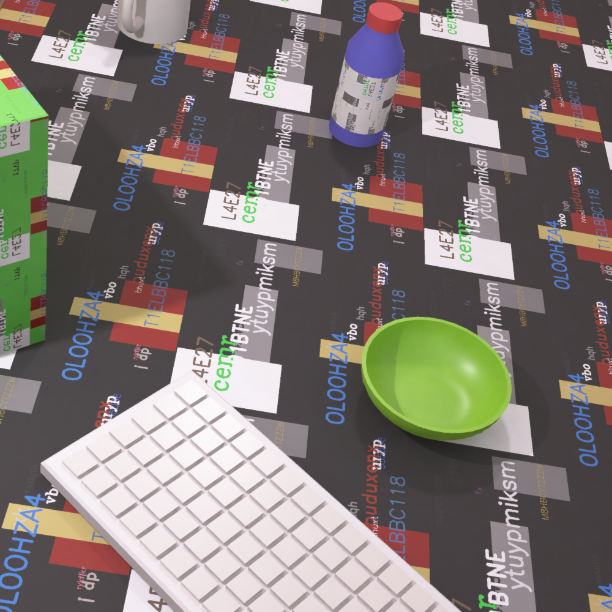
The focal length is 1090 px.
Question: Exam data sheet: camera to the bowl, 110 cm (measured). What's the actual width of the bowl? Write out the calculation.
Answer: Depth = 110.0 cm (from the question)
Opposite edges: (364, 347), (504, 410)
Size in pixels = sqrt((504 - 364)^2 + (410 - 347)^2) = 154 px
Real size = depth * size in pixels / focal length = 110.0 * 154 / 1090 = 15.5 cm
